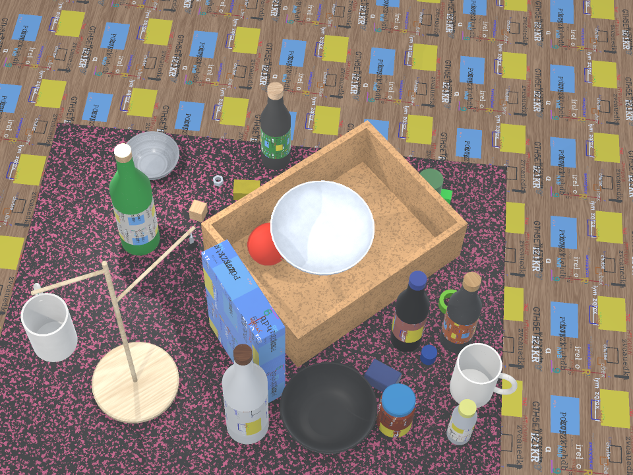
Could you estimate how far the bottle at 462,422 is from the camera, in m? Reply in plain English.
The distance from the camera to the bottle at 462,422 is 2.03 meters.
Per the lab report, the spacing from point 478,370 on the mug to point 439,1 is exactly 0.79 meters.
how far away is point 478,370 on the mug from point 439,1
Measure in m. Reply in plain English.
Point 478,370 on the mug and point 439,1 are 0.79 meters apart.
